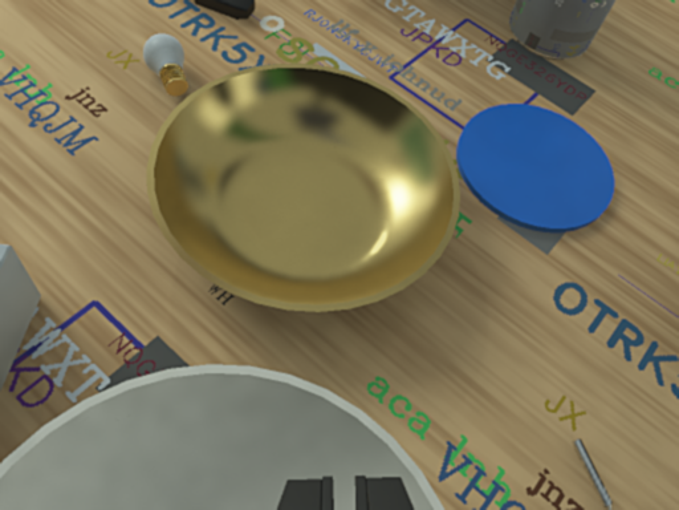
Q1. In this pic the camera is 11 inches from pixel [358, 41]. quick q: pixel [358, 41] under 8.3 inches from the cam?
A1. No

